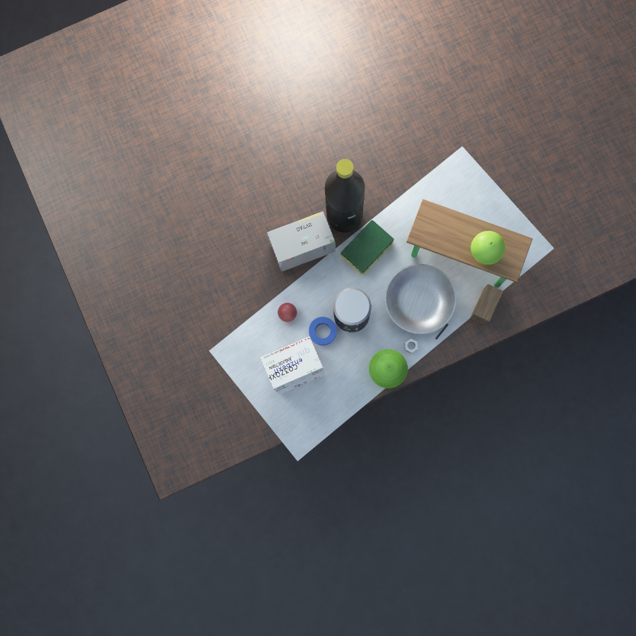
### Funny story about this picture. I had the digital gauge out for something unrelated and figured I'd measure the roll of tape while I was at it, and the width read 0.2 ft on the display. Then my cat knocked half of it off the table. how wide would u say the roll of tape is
0.2 ft.

